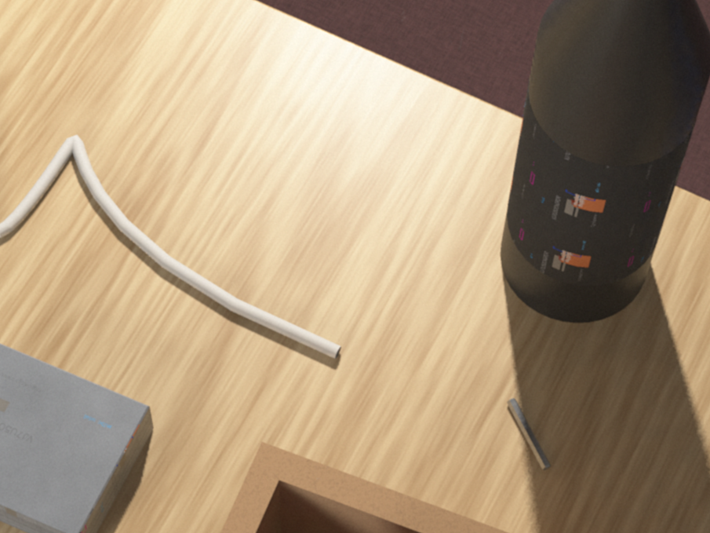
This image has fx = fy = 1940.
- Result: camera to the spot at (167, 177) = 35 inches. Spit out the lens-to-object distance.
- 35 inches.
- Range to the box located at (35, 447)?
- Approximately 31.4 inches.
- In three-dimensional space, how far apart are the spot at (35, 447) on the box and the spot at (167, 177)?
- Approximately 6 inches.
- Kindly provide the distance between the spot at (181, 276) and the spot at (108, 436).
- Approximately 3.6 inches.
